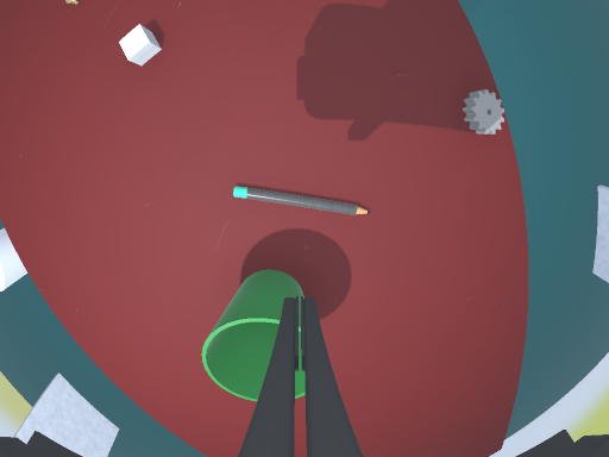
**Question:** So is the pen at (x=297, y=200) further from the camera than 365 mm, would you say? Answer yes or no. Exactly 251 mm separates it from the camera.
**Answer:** No

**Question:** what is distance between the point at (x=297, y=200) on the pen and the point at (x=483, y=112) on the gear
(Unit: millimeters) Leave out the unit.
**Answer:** 213

